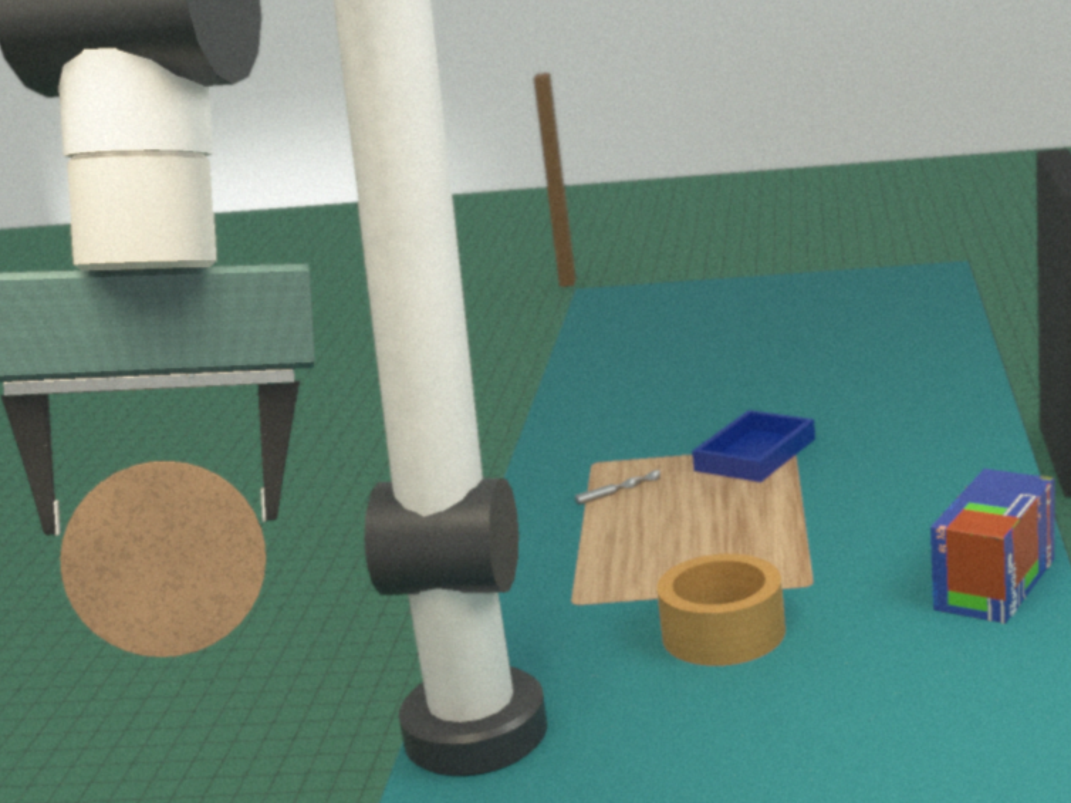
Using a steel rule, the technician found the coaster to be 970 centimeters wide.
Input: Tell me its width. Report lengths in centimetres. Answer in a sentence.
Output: That 970 centimeters doesn't fit this picture. I'd estimate 8.9 centimeters.
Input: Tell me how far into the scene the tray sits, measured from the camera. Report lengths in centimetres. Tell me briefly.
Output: 171.7 centimeters.
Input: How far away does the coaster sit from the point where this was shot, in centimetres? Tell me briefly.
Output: 76.3 centimeters from the camera.
